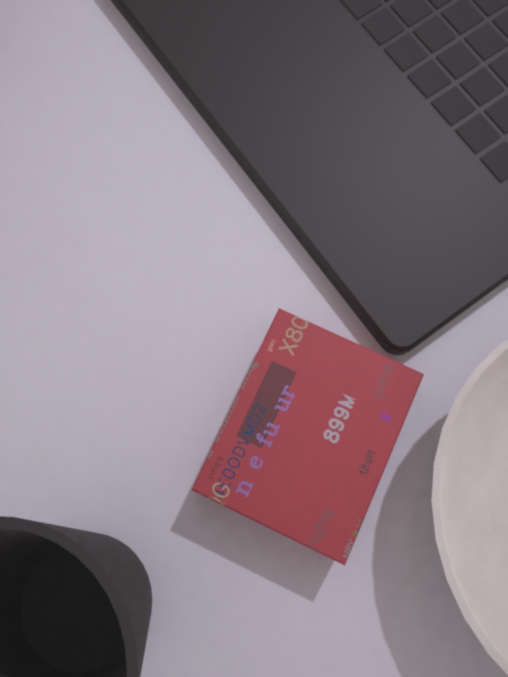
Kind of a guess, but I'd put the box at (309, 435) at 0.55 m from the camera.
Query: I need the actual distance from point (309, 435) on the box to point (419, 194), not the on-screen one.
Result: My estimate is 0.131 m.
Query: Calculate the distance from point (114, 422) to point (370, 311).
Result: Approximately 0.129 m.
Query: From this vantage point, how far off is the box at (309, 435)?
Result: I'd say 0.255 m.
